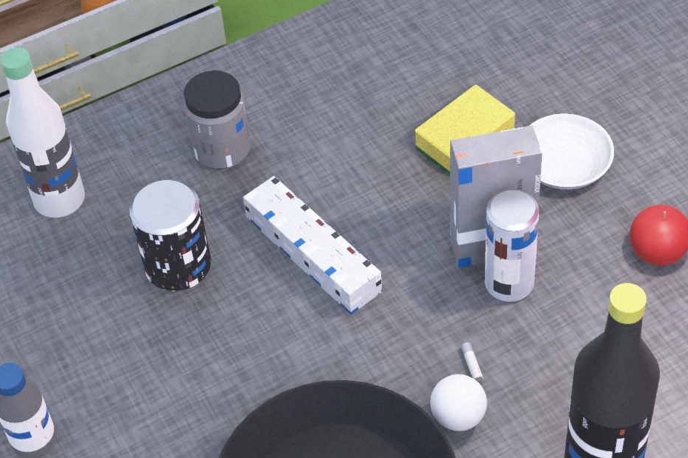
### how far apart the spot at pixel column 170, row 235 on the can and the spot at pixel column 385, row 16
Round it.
About 0.5m.

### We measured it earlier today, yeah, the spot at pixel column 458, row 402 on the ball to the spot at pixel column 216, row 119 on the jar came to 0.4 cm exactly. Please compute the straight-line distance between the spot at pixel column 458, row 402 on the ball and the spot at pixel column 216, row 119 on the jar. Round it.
I think there's been a mix-up: it looks like 0.4m, not 0.4 cm.

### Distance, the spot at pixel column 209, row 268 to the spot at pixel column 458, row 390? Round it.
About 0.3m.

